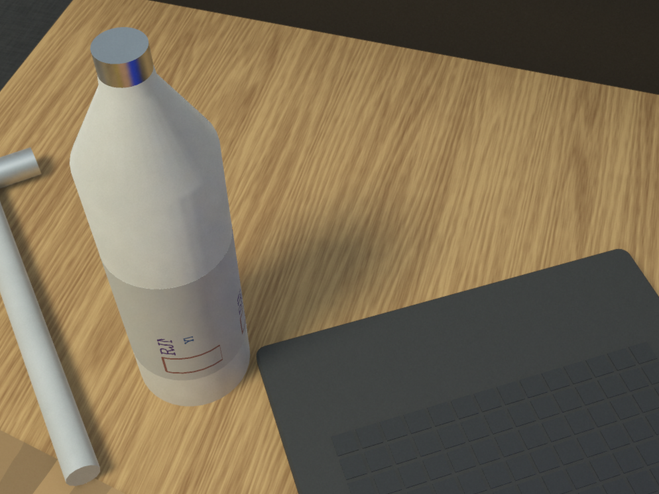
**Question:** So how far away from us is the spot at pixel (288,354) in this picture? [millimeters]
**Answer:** Roughly 680 mm from the viewpoint.

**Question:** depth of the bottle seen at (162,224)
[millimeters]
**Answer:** Its depth is about 498 mm.

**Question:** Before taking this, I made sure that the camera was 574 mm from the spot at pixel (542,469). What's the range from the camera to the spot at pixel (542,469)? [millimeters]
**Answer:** According to the information above, 574 mm.

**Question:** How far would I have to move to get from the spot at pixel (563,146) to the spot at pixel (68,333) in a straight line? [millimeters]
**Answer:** Straight line: 454 mm.

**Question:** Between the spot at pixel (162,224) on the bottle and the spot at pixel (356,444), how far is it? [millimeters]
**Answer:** I get 219 mm.

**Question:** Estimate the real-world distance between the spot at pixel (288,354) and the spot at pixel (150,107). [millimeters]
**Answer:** I get 256 mm.

